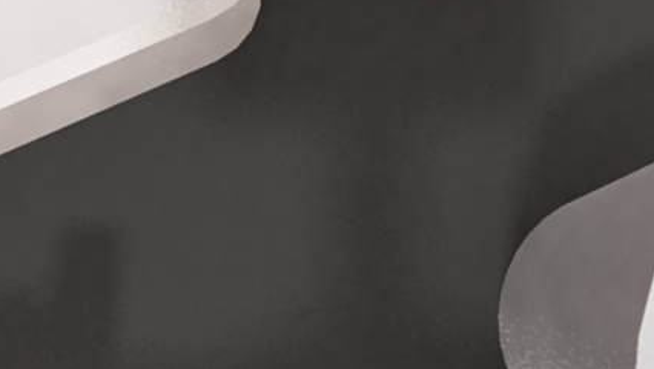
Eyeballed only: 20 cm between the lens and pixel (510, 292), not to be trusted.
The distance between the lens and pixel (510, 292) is 15.4 cm.
